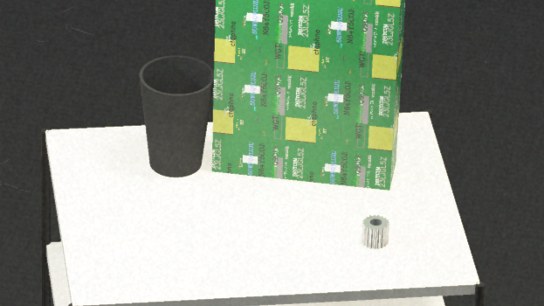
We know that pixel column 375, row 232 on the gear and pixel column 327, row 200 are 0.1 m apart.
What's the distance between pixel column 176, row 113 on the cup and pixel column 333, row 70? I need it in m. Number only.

0.17

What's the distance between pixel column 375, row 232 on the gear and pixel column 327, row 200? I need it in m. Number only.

0.1

